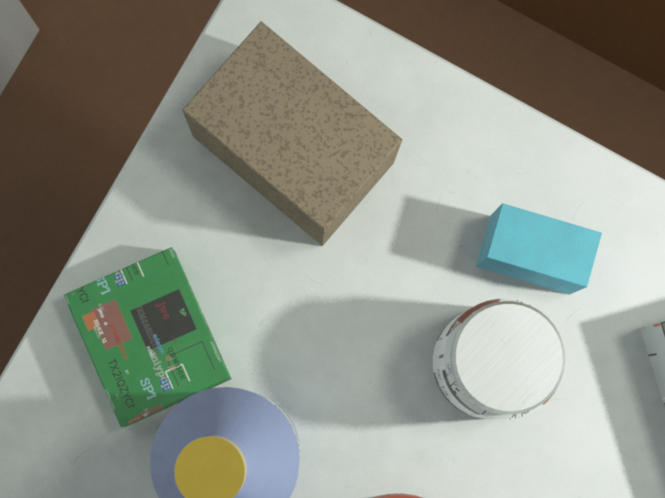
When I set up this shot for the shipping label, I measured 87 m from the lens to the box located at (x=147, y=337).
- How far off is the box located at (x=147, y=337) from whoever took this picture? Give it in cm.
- About 87 cm, going by the photo. Is 87 m a typo?
